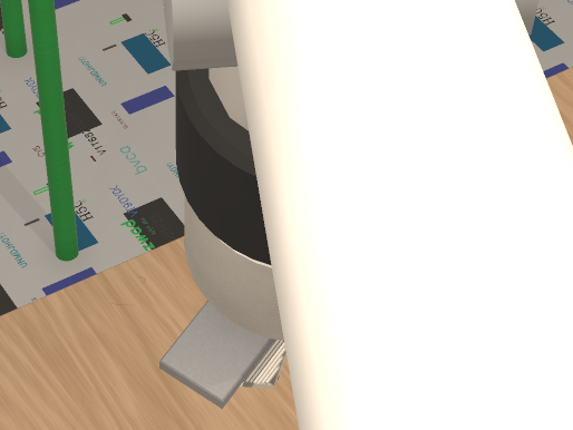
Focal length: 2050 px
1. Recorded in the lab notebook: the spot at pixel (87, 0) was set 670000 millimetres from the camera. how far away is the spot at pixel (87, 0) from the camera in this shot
I think there's been a mix-up: it looks like 2807 millimetres, not 670000 millimetres.
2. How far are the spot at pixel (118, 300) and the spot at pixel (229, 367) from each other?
Around 575 millimetres.
